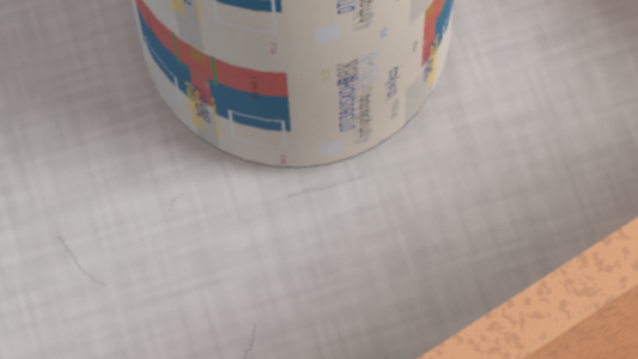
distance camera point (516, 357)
About 44 centimeters.
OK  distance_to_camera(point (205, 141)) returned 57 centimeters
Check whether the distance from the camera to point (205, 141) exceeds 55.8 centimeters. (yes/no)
Yes.
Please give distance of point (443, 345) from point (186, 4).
About 9.2 centimeters.
